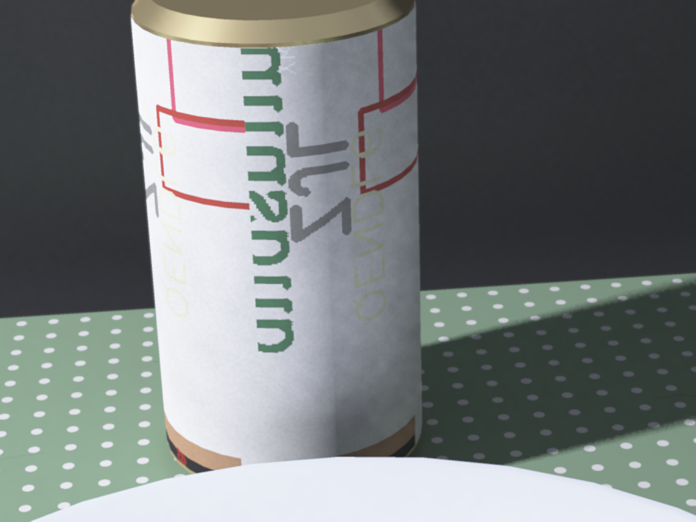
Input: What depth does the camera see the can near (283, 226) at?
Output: Roughly 39.6 centimetres.
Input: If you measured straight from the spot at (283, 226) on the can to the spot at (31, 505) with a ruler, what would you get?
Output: Roughly 10 centimetres.
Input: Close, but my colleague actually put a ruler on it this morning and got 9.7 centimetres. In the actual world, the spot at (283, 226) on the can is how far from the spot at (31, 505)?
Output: 9.7 centimetres.
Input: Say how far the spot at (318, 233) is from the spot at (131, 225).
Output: Roughly 17.5 centimetres.
